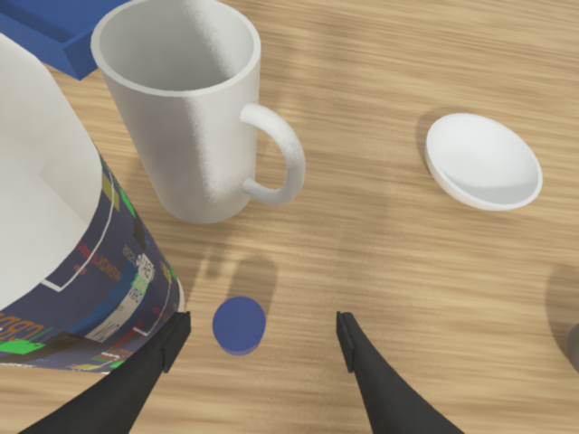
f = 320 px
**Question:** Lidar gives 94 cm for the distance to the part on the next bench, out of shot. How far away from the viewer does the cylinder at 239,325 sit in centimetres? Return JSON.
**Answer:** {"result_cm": 16.3}

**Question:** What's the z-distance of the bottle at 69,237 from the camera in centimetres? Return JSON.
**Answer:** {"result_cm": 7}

